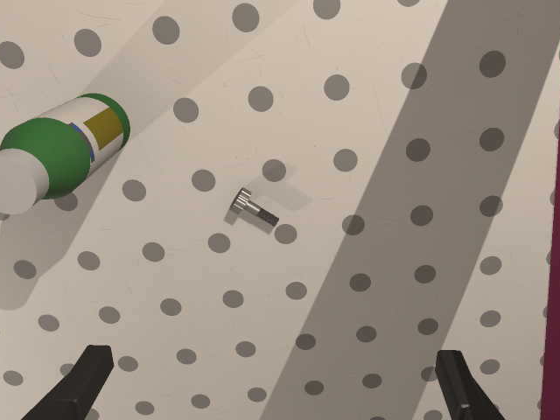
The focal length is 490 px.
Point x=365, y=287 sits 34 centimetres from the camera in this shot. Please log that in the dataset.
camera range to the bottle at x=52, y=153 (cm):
22.2
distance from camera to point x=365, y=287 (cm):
34
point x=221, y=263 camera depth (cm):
33.7
